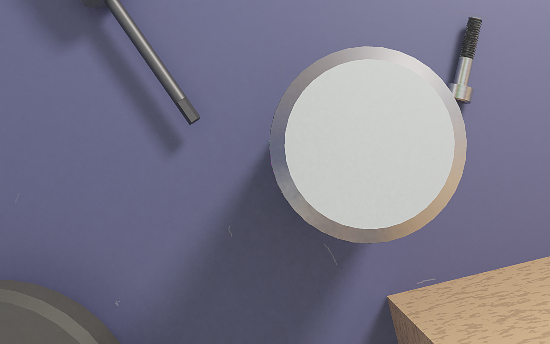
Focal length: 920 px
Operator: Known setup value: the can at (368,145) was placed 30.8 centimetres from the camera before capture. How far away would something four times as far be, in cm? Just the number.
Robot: 123.2
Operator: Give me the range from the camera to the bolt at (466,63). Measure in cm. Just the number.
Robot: 46.7
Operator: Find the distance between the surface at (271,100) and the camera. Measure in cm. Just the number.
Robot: 47.8
